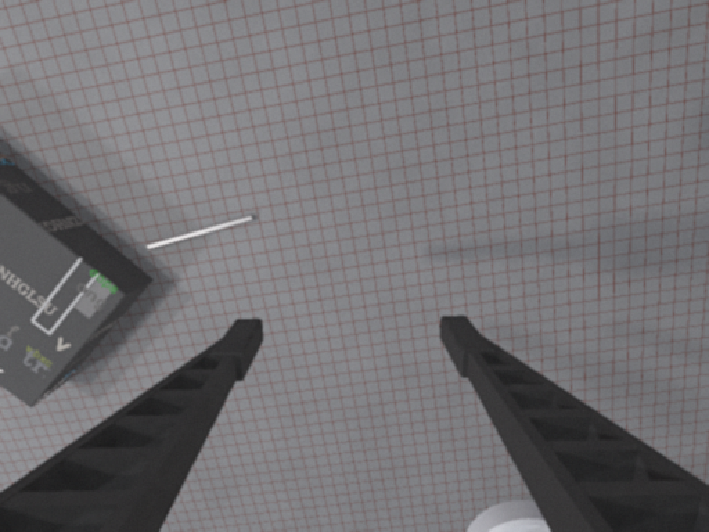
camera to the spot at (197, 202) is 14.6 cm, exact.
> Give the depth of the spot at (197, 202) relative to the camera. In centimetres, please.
14.6 cm
